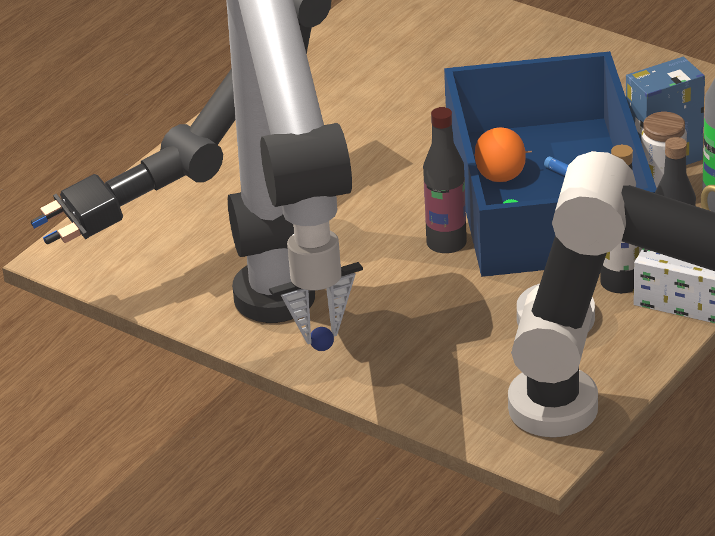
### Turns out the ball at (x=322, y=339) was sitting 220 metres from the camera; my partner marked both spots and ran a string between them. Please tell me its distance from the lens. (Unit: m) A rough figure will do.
I think there's been a mix-up: it looks like 3.7 metres, not 220 metres.

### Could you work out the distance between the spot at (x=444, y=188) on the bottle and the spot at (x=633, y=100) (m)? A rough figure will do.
0.4 metres.

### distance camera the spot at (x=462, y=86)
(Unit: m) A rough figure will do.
4.3 metres.

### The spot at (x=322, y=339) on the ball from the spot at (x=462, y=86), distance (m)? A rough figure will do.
0.8 metres.

